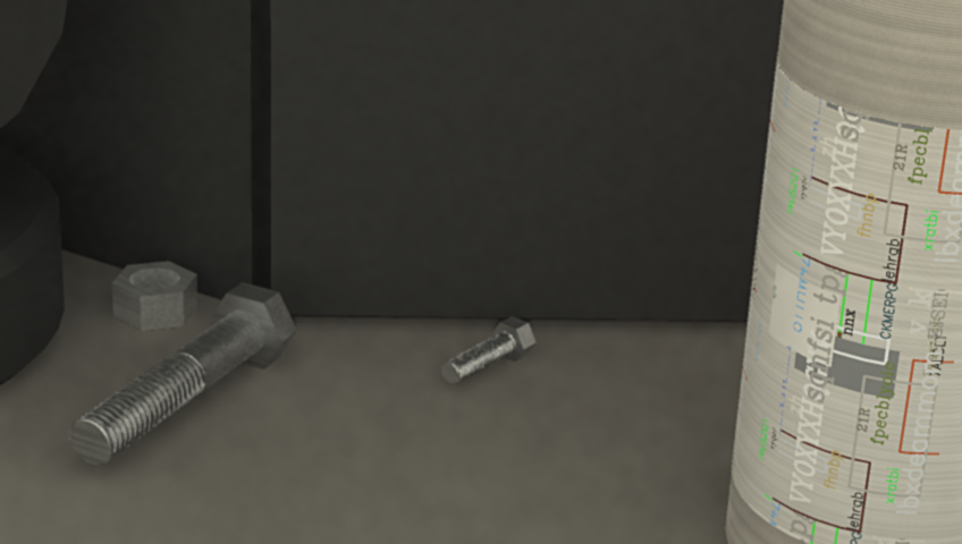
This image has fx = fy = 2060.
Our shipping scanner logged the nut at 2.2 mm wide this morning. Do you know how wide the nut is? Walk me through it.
2.2 mm can't be right, so I'll go by the picture.
Depth ≈ 53.8 cm
Edge pixels: (112, 296), (196, 296)
Size in the image = 196 - 112 = 84 px
Actual size = depth · size in the image / focal length = 53.8 · 84 / 2060 = 2.2 cm
